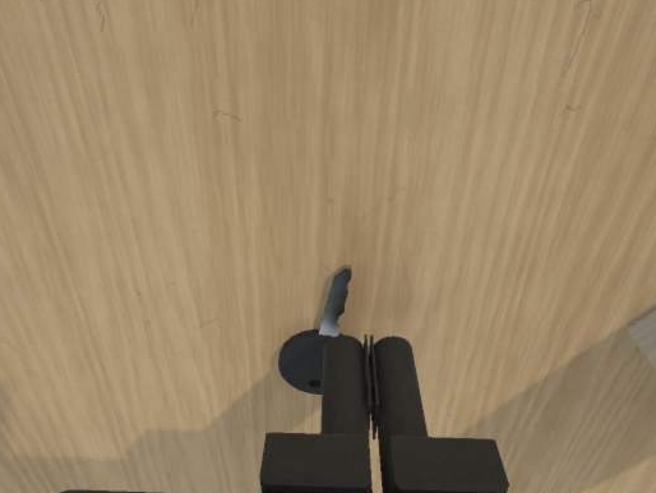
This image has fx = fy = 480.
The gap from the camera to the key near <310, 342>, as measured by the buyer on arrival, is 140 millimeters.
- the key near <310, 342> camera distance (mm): 140
